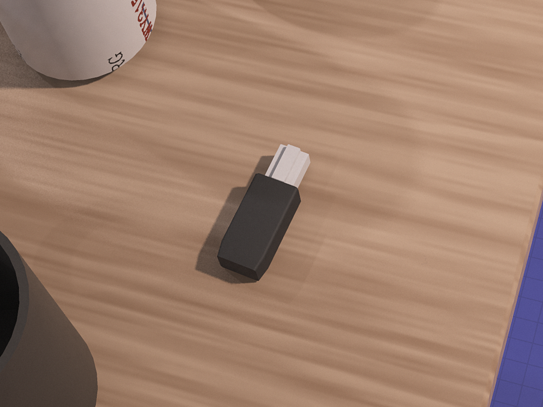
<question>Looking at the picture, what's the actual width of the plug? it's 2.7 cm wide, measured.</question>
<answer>2.7 cm</answer>
